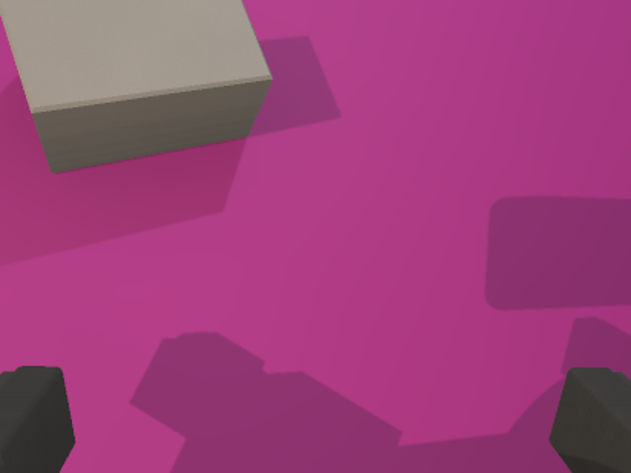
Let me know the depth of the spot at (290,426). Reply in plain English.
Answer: The spot at (290,426) is at a depth of 13.9 cm.
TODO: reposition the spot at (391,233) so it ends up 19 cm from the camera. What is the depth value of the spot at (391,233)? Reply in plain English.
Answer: The range from the camera to the spot at (391,233) is 17.3 cm.
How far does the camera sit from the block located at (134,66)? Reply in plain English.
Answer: The distance from the camera to the block located at (134,66) is 12.2 cm.
